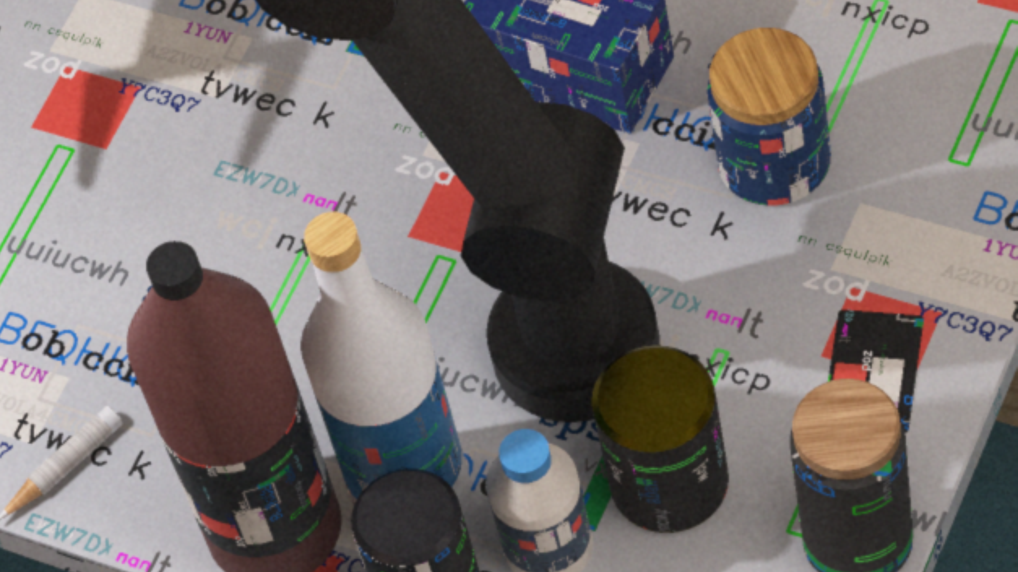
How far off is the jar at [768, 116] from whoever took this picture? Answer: 2.27 m
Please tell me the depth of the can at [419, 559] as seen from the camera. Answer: 2.14 m
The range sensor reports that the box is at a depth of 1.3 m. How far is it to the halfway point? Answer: 0.65 m
